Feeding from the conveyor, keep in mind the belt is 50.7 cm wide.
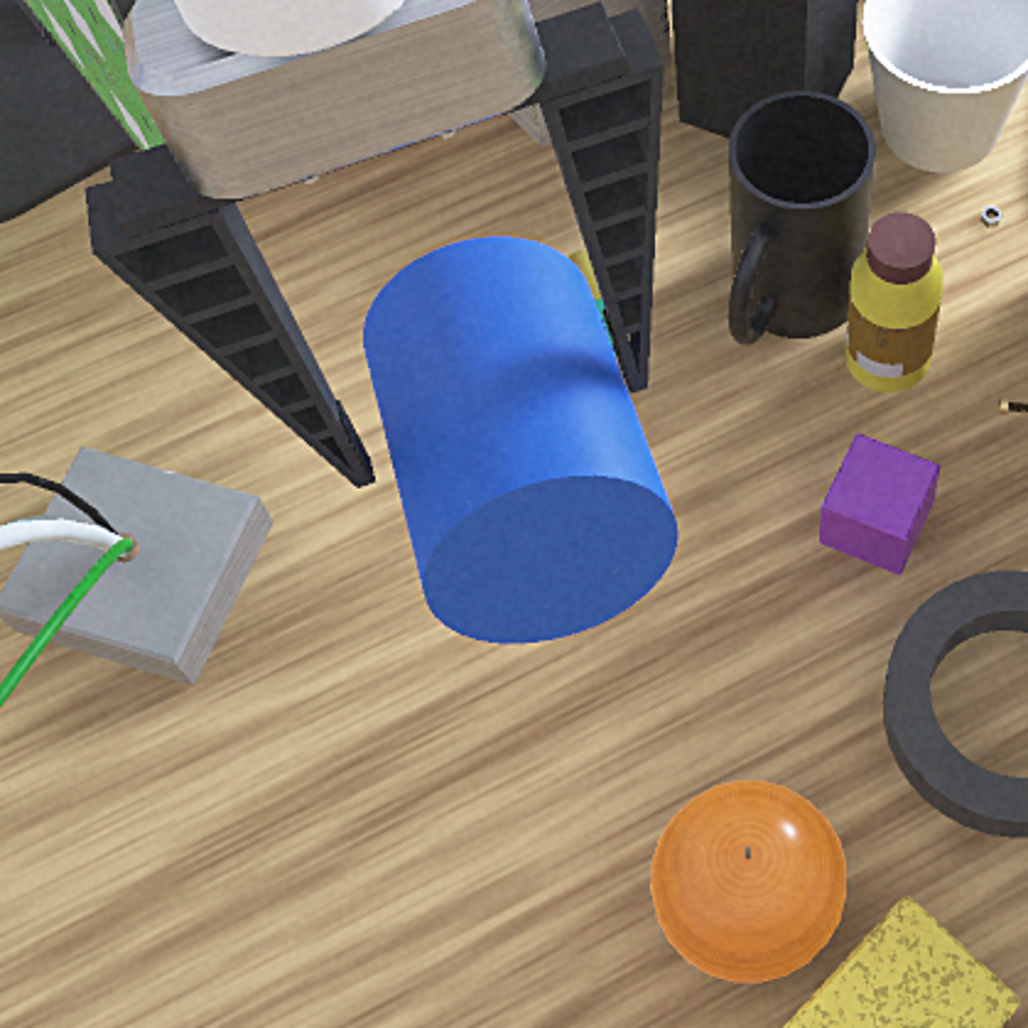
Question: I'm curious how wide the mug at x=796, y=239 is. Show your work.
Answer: Depth ≈ 79.8 cm
Edges: (732, 218), (869, 218)
Apparent size = 869 - 732 = 137 px
Focal length ≈ 1750 px
True size = depth * apparent size / focal length = 79.8 * 137 / 1750 = 6.2 cm
